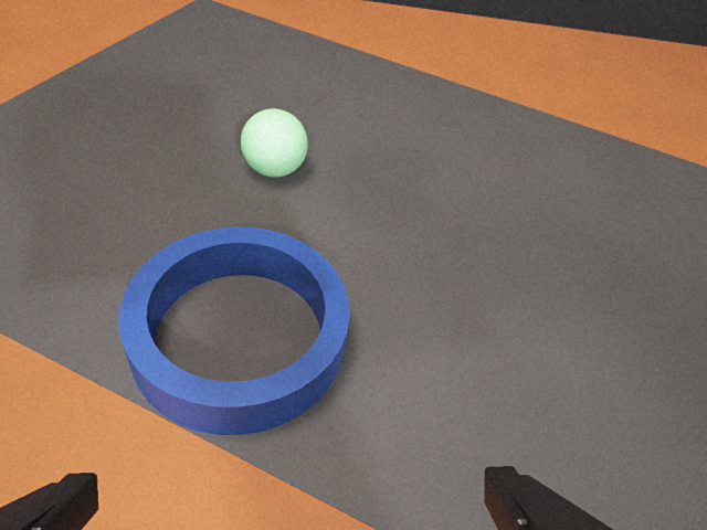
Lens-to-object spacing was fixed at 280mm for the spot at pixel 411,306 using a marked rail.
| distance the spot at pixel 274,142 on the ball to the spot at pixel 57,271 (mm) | 129 |
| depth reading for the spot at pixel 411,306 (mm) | 280 |
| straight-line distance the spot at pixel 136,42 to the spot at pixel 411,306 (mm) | 312 |
